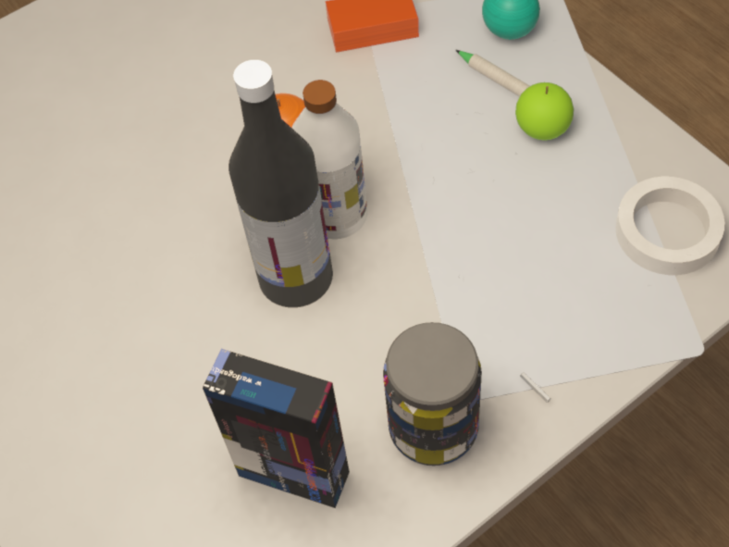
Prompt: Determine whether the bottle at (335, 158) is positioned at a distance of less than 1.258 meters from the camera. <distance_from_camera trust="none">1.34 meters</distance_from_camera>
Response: yes

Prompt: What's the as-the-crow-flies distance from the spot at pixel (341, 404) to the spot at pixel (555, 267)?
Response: 0.258 meters

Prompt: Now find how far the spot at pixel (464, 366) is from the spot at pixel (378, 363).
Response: 0.166 meters

